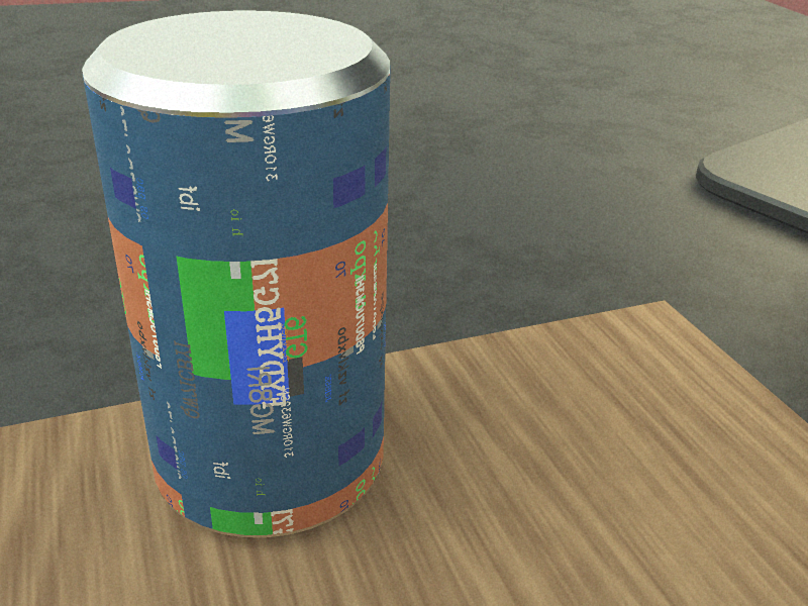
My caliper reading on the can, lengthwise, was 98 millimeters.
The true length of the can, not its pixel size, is 98 millimeters.
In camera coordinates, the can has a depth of 130 millimeters.
